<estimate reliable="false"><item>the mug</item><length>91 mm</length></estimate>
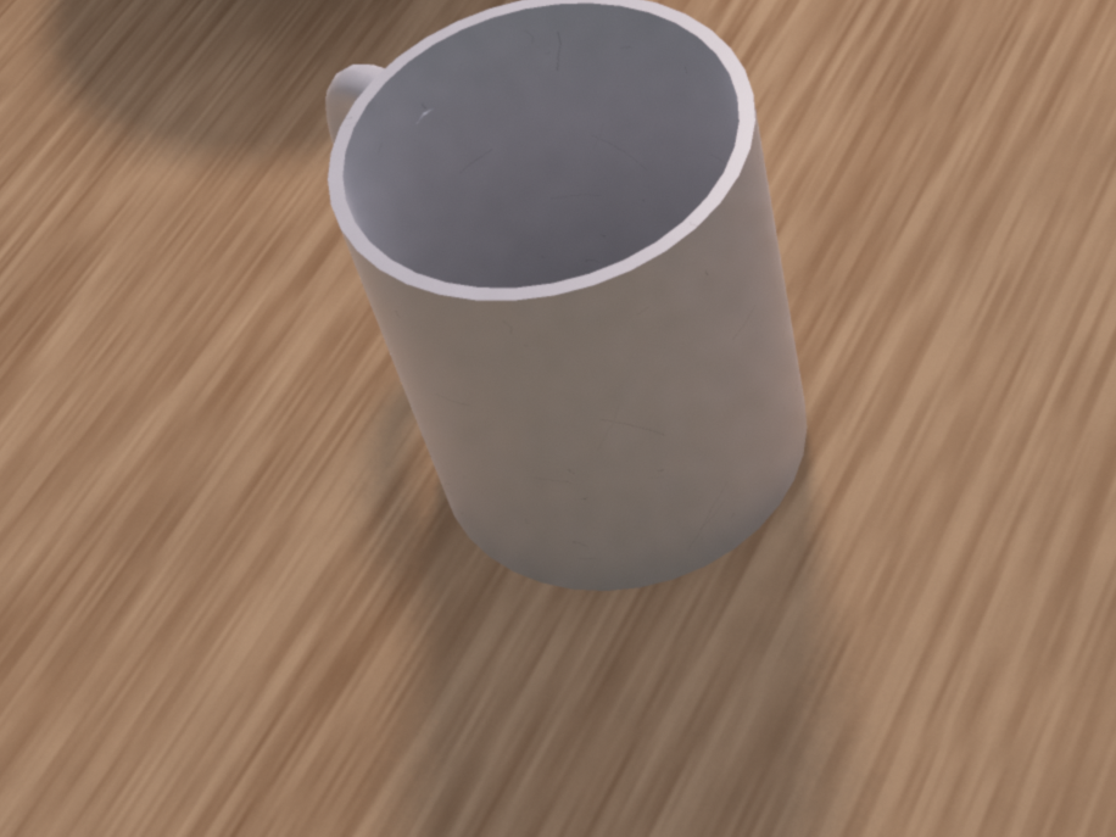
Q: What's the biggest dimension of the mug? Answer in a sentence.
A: That's around 125 mm.
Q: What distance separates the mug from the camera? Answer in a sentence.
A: I'd say 387 mm.
